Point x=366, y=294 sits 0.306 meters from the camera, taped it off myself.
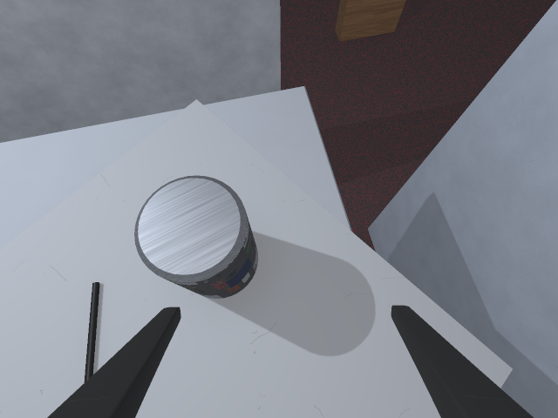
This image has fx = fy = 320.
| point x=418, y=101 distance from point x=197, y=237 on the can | 1.501 meters |
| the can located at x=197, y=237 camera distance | 0.209 meters |
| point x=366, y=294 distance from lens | 0.306 meters |
